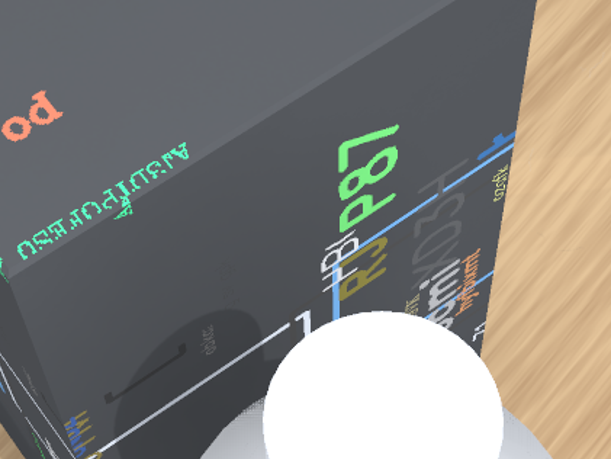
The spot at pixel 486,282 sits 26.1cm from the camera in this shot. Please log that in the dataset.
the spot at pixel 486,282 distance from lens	26.1cm
